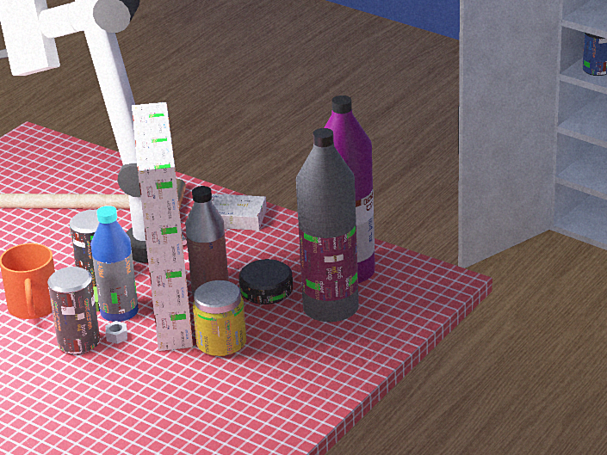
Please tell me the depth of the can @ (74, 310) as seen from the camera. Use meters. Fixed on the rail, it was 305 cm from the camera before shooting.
3.05
